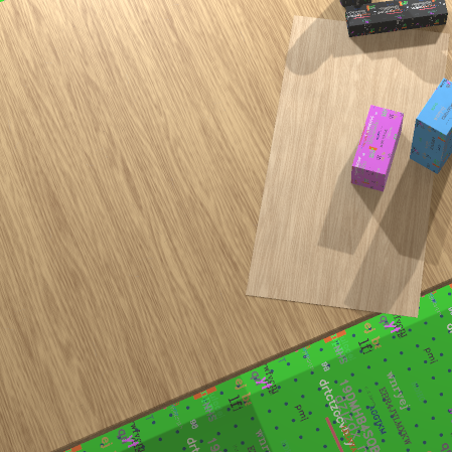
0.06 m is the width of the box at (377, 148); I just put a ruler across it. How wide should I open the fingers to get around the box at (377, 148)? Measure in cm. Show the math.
Actual size ≈ 6.0 cm, as given
Answer: 6.0 cm
